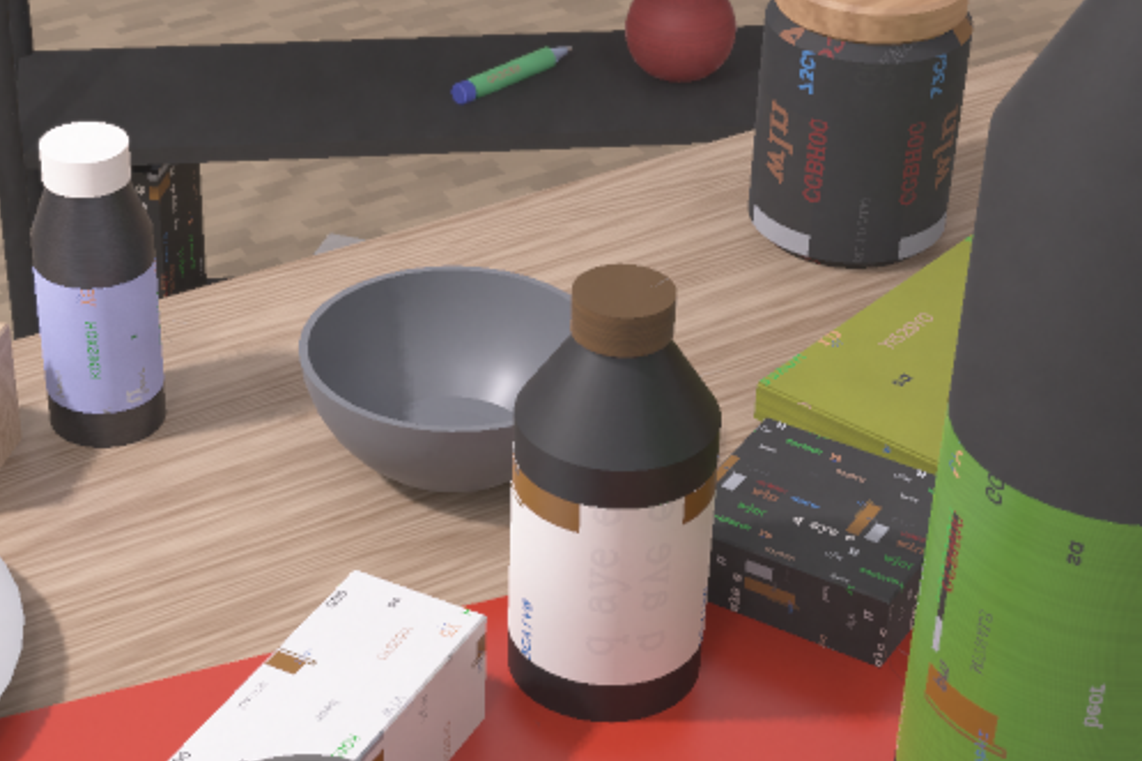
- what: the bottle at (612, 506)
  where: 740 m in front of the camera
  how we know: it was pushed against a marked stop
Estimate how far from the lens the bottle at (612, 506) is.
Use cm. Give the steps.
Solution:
740 m can't be right, so I'll go by the picture.
Actual span ≈ 14.2 cm
Edges: (607, 721), (622, 266)
Span in the image = √((622 − 607)² + (721 − 266)²) = 455 px
Focal length ≈ 2490 px
Distance = focal length × actual span ÷ span in the image = 2490 × 14.2 ÷ 455 = 77.7 cm
